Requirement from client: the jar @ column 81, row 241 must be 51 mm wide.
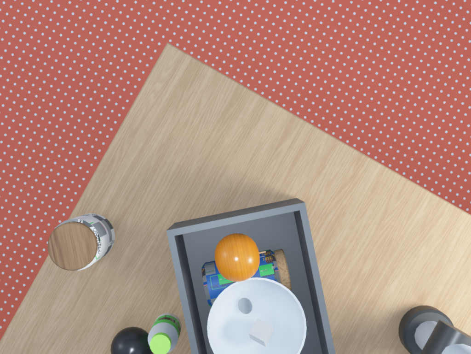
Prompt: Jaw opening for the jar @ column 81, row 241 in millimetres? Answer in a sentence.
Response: The true width of the jar @ column 81, row 241 is 70 mm.

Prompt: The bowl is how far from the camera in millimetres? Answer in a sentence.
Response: The bowl has a depth from the camera of 950 mm.

